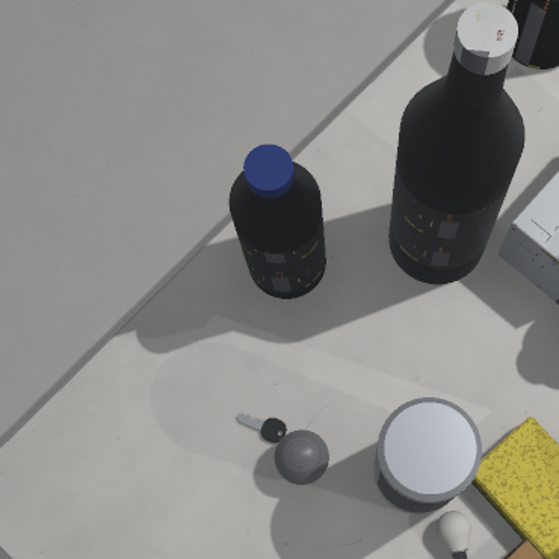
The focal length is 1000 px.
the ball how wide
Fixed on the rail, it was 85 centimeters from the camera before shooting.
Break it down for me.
Depth = 85.0 cm (your figure)
Endpoints: (282, 476), (320, 438)
Apparent span = sqrt((320 - 282)^2 + (476 - 438)^2) = 54 px
True span = depth * apparent span / focal length = 85.0 * 54 / 1000 = 4.6 cm
